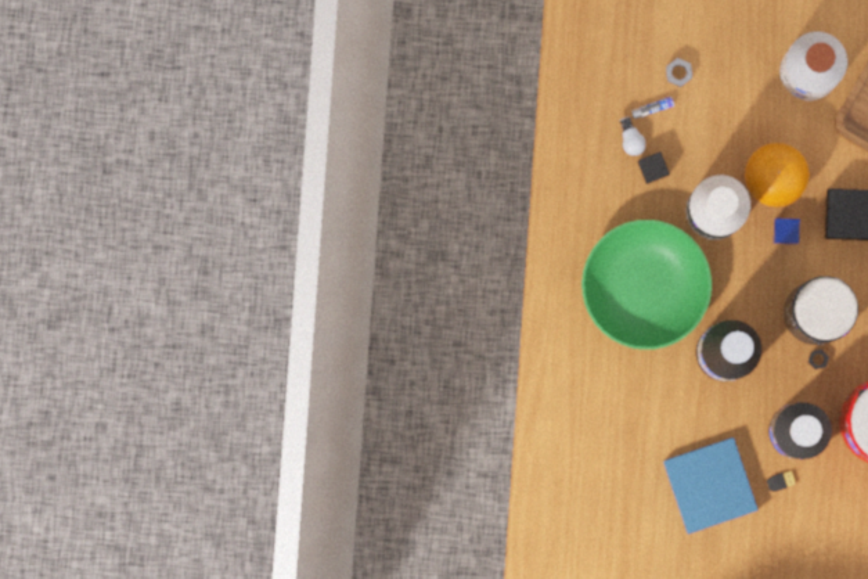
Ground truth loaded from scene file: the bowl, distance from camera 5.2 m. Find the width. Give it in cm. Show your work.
Distance from the camera ≈ 520.0 cm (your figure)
Opposite edges: (582, 285), (710, 285)
Apparent size = 710 - 582 = 128 px
Focal length ≈ 3780 px
Real size = distance from the camera * apparent size / focal length = 520.0 * 128 / 3780 = 17.6 cm
